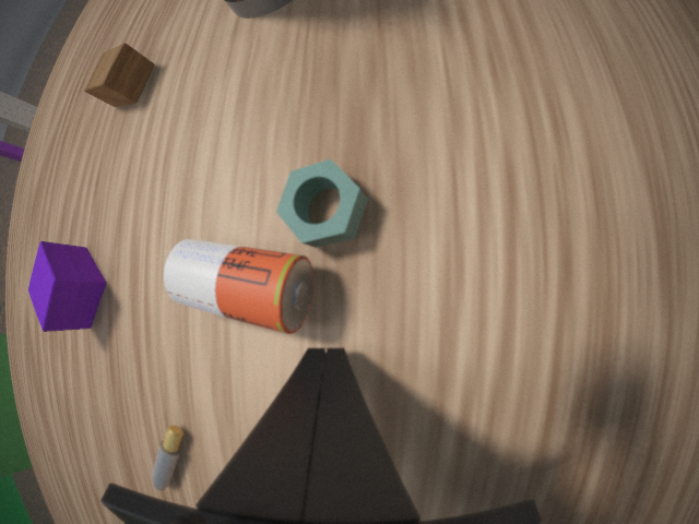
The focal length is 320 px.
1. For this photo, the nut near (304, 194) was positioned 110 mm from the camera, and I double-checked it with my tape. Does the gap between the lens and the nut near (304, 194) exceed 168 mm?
No
